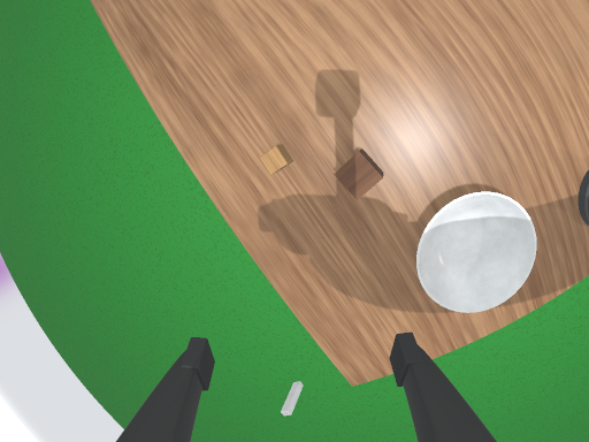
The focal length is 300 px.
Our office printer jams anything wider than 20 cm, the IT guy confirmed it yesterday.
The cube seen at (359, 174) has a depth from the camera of 30.6 cm.
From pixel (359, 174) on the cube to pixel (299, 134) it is 9.3 cm.
